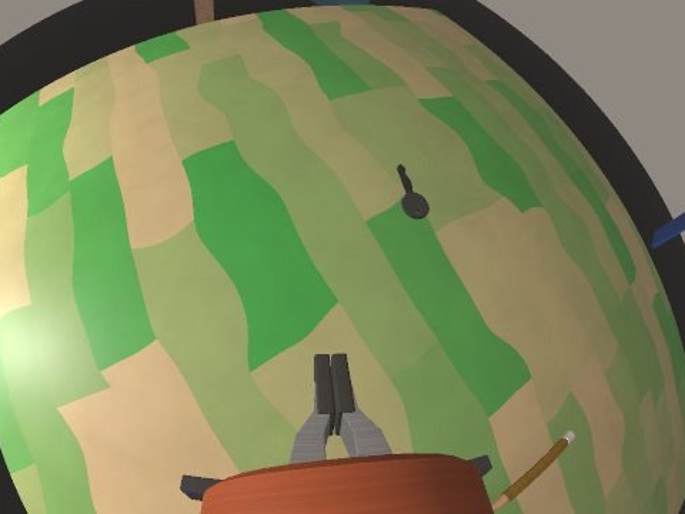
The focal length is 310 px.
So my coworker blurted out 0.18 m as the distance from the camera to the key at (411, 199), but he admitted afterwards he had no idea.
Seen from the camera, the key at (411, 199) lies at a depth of 0.24 m.
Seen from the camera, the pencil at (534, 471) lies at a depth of 0.17 m.
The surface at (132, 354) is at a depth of 0.15 m.
